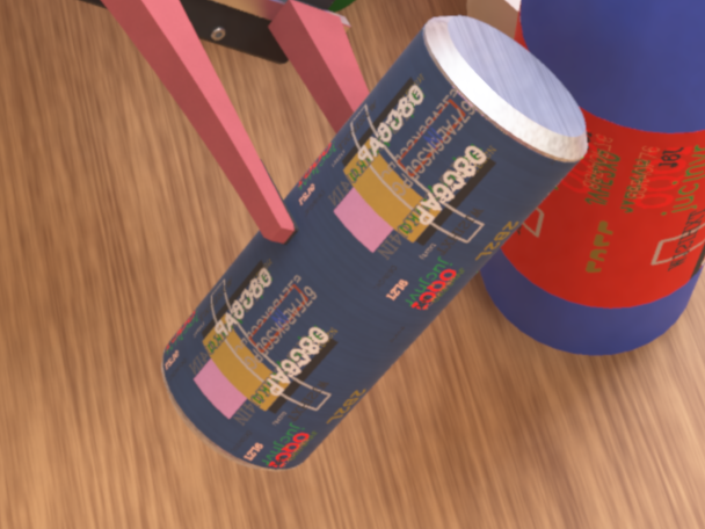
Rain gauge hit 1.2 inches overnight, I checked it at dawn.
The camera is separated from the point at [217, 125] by 17.1 inches.
